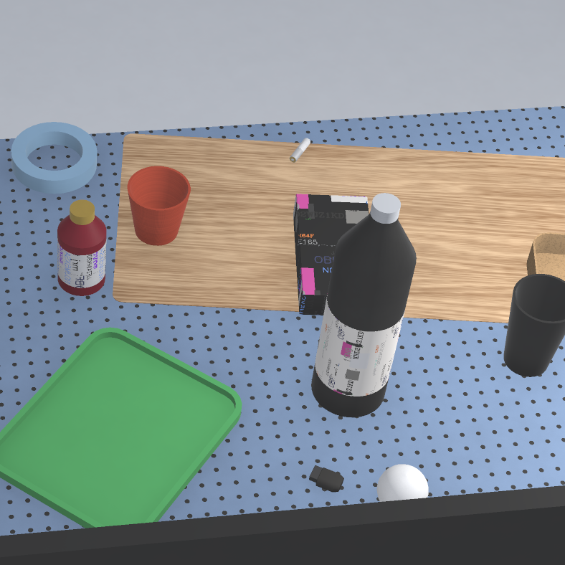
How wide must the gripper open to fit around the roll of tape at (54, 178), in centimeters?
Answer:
~11 centimeters.
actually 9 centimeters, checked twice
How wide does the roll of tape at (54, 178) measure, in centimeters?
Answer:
9 centimeters.
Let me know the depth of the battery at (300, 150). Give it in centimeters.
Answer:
~176 centimeters.
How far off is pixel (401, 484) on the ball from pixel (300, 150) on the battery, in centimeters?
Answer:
~47 centimeters.
